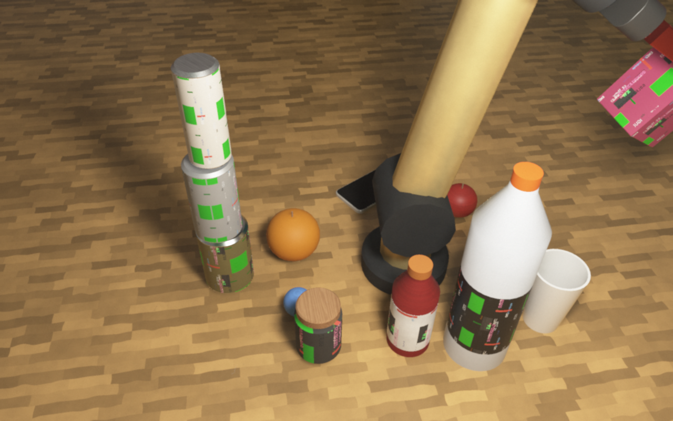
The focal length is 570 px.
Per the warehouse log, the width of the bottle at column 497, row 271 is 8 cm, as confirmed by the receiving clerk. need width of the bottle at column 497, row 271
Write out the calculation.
Actual size ≈ 8.0 cm, as given
There's nothing to calculate: the width is 8.0 cm.
